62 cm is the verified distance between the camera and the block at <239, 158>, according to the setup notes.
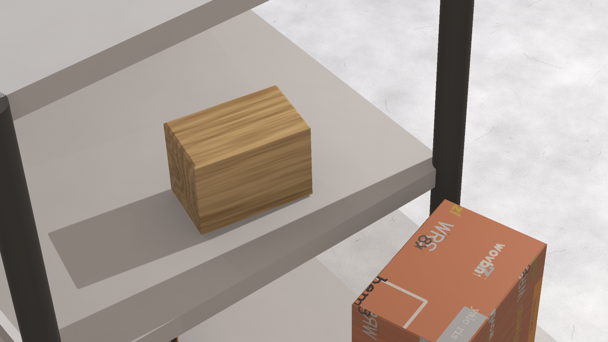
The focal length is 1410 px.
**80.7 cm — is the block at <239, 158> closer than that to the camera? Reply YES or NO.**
YES

